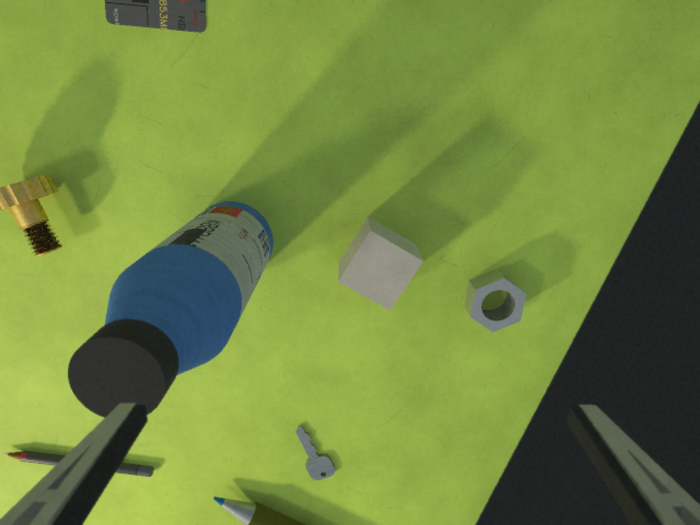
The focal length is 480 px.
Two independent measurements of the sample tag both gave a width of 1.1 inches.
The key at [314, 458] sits 13.8 inches from the camera.
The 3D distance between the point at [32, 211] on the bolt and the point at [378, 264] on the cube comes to 7.8 inches.
